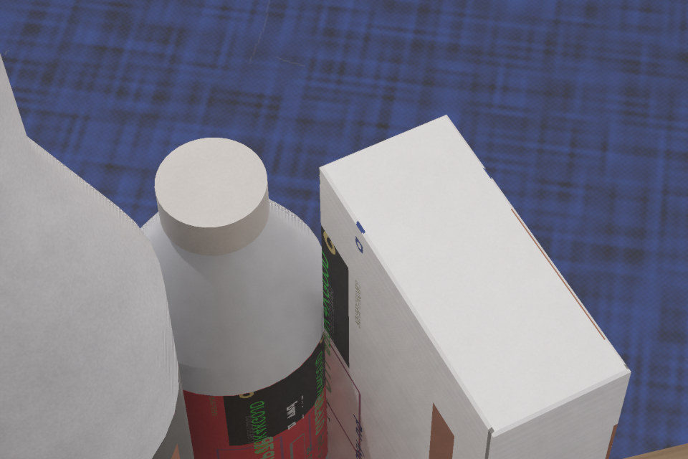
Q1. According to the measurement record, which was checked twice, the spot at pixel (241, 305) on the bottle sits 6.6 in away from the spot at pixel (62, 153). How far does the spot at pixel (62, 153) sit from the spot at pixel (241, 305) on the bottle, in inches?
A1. 6.6 in

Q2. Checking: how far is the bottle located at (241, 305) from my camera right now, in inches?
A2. 14.7 in

